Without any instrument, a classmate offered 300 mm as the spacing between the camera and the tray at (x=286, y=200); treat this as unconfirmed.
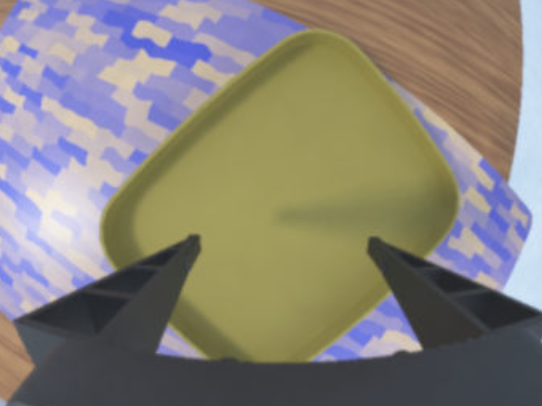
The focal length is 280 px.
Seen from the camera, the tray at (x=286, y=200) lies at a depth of 214 mm.
